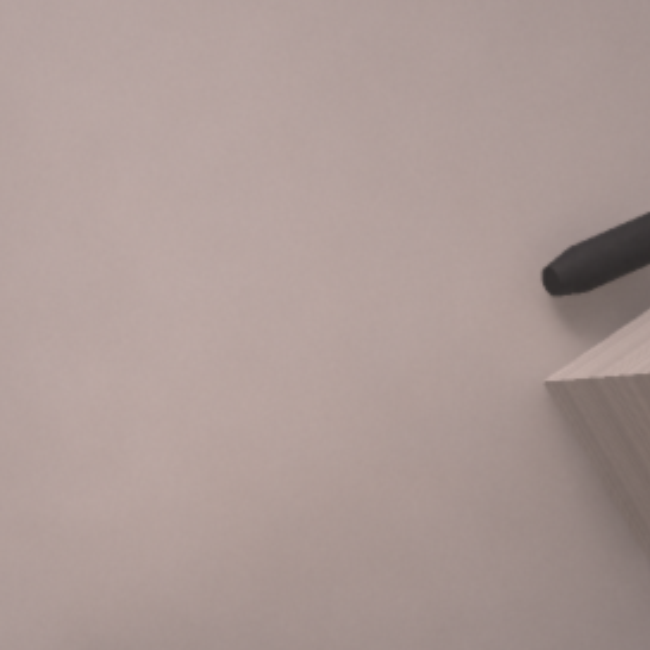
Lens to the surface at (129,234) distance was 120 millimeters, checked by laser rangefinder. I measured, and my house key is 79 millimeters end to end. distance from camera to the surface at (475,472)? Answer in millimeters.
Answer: 123 millimeters.
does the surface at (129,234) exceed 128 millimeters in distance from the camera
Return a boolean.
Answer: False
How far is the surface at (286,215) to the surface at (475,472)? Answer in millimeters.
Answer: 64 millimeters.
